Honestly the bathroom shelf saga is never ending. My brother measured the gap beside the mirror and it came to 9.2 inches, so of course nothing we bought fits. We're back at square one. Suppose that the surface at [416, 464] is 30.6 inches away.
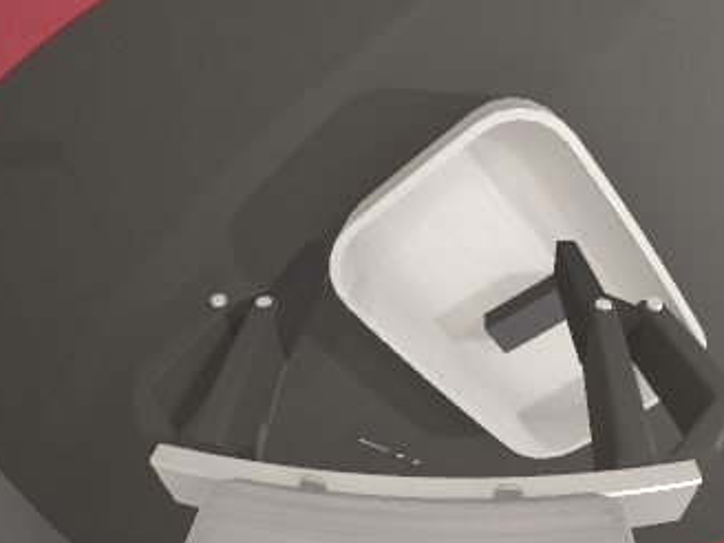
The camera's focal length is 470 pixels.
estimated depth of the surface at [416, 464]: 30.6 inches
